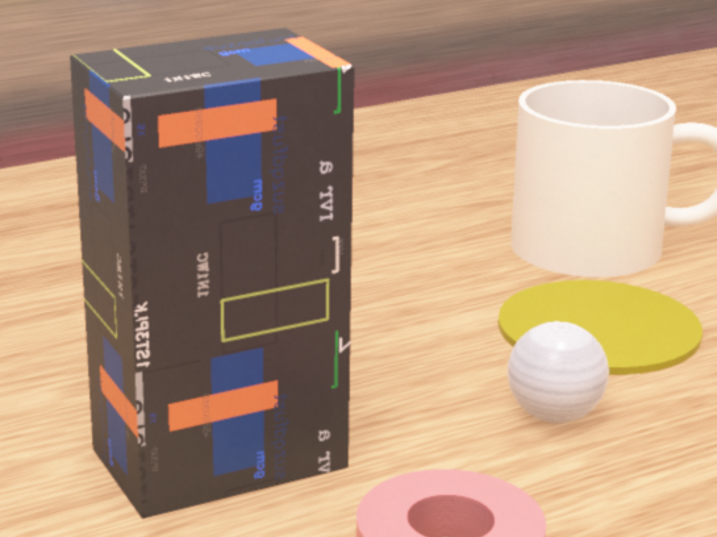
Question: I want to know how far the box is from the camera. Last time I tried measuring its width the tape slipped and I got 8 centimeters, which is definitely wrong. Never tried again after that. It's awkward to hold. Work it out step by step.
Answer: Physical span ~ 10.6 cm
Edges: (82, 280), (350, 265)
Apparent span = sqrt((350 - 82)**2 + (280 - 265)**2) = 268 px
Focal length ~ 1600 px
Depth = focal length * physical span / apparent span = 1600 * 10.6 / 268 = 63.3 cm
